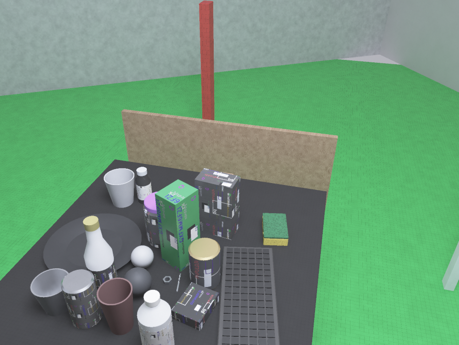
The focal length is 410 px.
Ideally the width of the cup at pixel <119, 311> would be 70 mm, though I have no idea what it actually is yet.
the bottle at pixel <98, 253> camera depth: 861 mm.
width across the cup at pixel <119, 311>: 62 mm.
